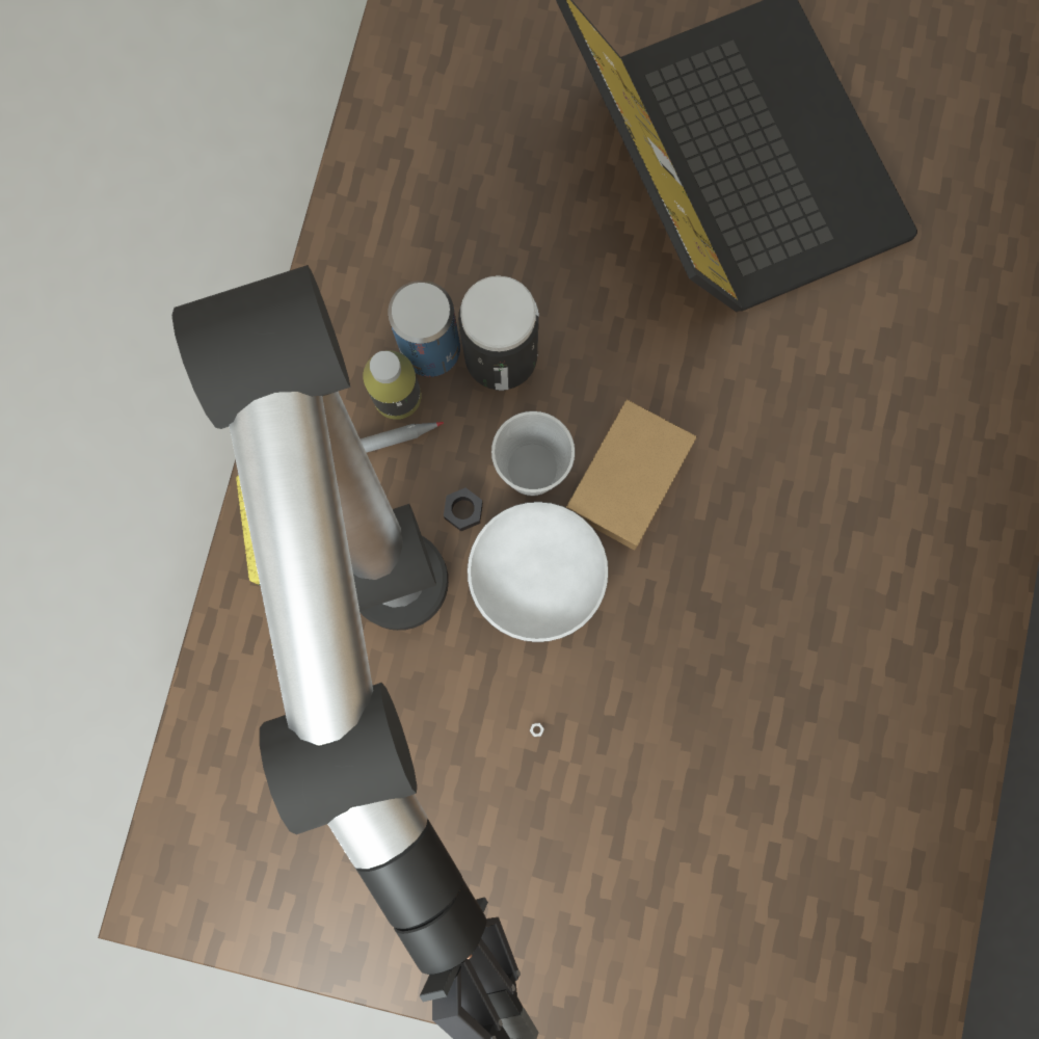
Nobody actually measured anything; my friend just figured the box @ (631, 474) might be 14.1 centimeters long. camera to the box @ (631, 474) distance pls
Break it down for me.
True size ≈ 13.7 cm
Opposite edges: (599, 530), (661, 418)
Size in pixels = √((661 - 599)² + (530 - 418)²) = 128 px
Focal length ≈ 1110 px
Depth = focal length · true size / size in pixels = 1110 · 13.7 / 128 = 118.8 cm
